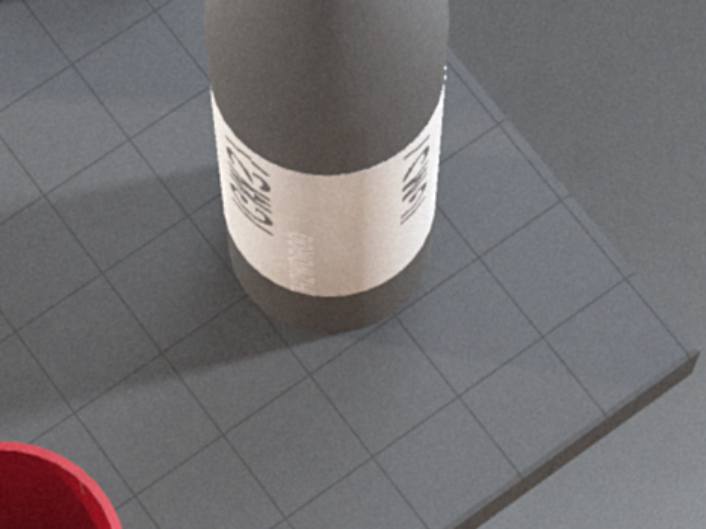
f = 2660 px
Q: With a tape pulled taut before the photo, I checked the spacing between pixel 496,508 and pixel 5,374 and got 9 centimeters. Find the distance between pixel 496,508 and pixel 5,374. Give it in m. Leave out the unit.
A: 0.09
